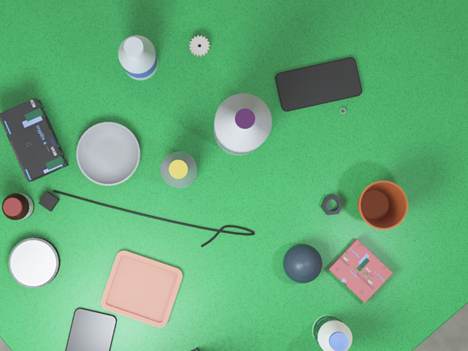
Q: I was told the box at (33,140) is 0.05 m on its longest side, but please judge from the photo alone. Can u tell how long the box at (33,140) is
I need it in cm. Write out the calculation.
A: Depth: about 207.9 cm
Opposite edges: (18, 105), (48, 174)
Span in pixels = sqrt((48 - 18)^2 + (174 - 105)^2) = 75 px
Focal length: about 1240 px
True span = depth * span in pixels / focal length = 207.9 * 75 / 1240 = 12.6 cm
